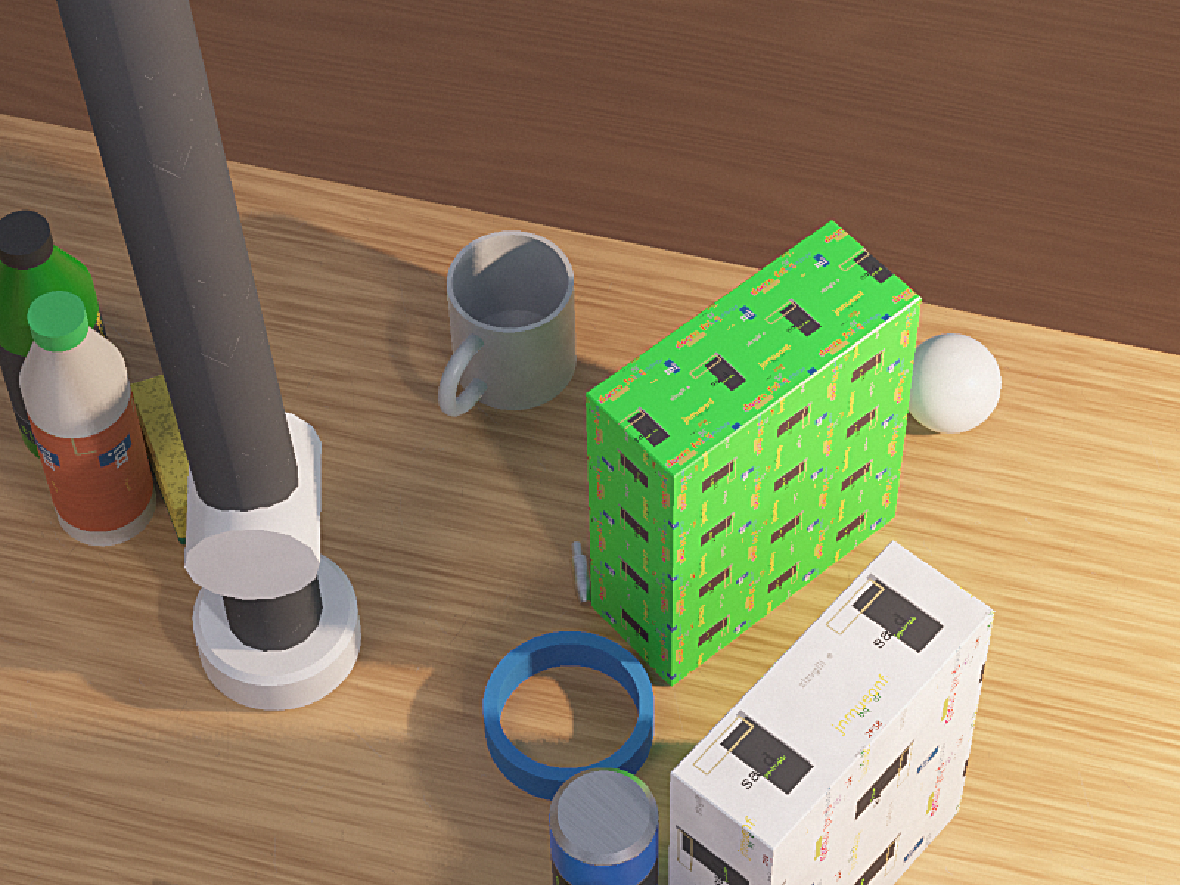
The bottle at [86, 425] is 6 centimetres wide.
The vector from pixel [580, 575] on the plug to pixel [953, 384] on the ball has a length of 26 centimetres.
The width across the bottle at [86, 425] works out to 6 centimetres.
